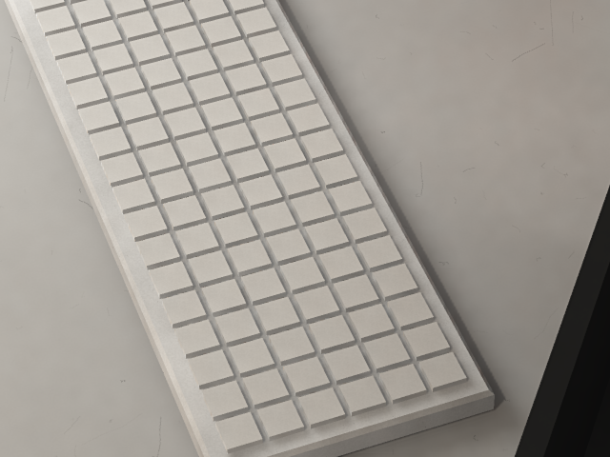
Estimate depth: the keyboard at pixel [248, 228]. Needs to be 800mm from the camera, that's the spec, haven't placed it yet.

1097mm.

